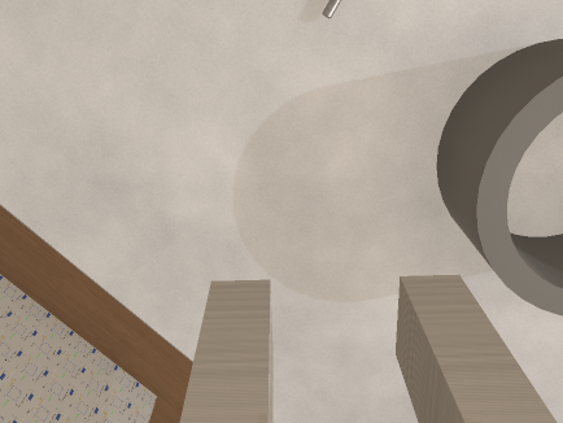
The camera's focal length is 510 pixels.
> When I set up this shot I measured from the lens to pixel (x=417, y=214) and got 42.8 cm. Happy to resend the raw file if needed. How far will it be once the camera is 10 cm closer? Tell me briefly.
Going by the figure you gave, it's 32.8 cm.
